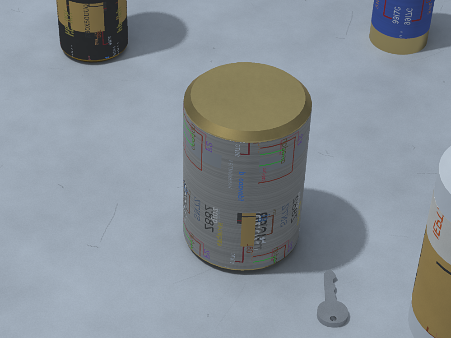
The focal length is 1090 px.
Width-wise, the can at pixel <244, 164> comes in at 72 mm.
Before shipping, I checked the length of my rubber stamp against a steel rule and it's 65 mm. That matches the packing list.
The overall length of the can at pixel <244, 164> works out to 126 mm.
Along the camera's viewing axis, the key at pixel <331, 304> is 649 mm out.
